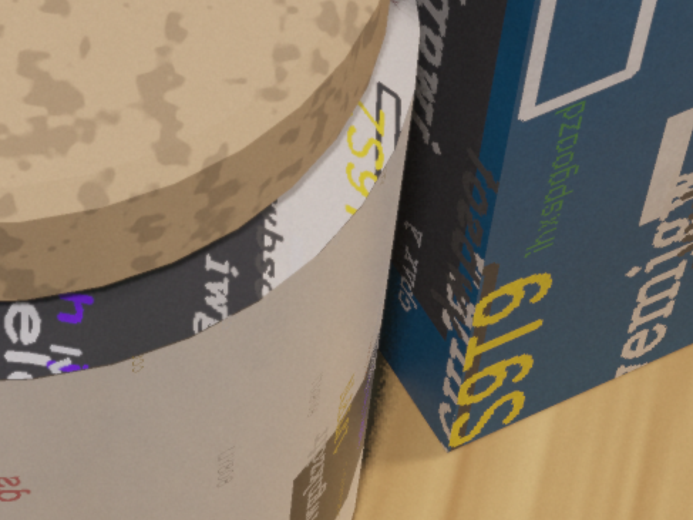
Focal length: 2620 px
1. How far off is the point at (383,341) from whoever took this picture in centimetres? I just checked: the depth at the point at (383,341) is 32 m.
Roughly 32 centimeters. The 32 m figure must have the wrong number or unit.
